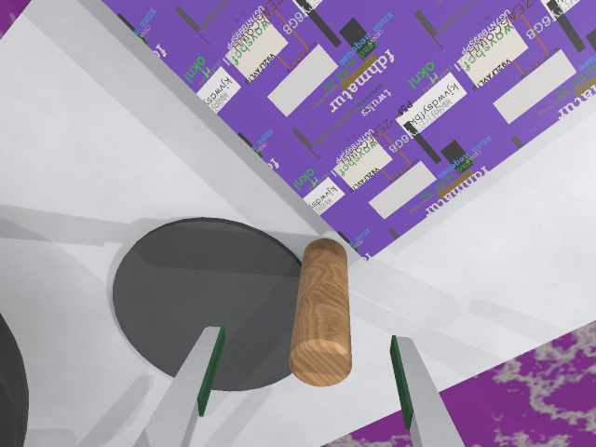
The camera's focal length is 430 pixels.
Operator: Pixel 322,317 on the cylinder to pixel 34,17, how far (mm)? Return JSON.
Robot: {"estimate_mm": 148}
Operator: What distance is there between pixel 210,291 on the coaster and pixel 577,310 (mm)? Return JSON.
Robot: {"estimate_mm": 167}
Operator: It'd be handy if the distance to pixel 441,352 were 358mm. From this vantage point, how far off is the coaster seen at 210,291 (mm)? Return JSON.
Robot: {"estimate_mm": 198}
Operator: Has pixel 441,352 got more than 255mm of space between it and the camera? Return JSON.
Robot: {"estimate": false}
